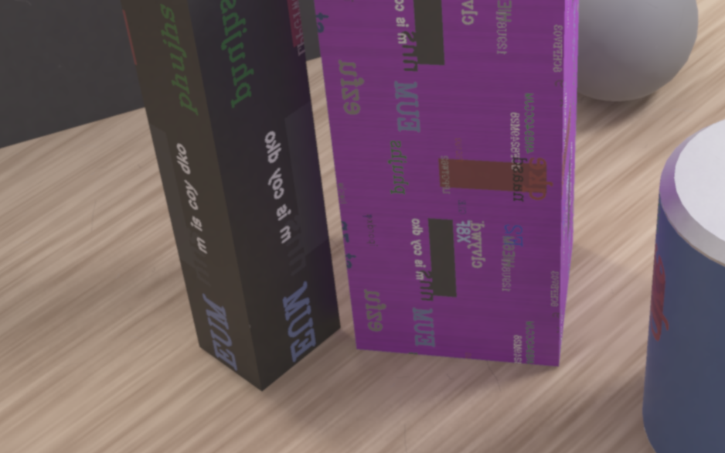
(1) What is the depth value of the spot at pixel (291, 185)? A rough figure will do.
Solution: 48 cm
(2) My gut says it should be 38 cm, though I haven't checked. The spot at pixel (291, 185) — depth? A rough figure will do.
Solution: 48 cm
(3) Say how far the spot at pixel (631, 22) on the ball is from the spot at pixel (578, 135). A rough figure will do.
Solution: 6 cm
